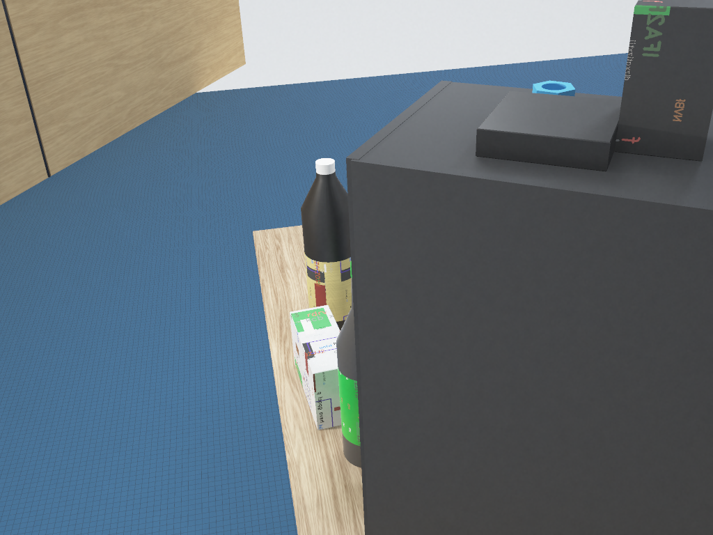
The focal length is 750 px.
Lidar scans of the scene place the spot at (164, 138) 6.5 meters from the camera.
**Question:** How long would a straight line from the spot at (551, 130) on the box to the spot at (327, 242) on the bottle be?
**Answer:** 0.816 meters

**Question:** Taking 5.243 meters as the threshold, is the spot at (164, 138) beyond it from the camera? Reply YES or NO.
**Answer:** YES

